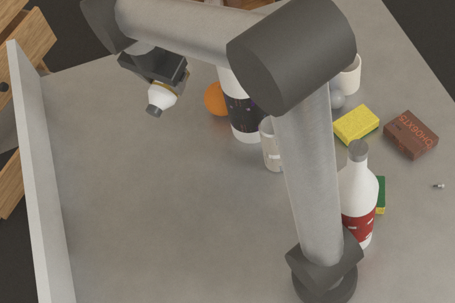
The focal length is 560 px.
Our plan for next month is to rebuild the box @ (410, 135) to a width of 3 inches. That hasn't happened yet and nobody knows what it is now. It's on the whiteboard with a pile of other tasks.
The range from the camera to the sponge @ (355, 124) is 45 inches.
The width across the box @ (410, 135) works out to 4 inches.
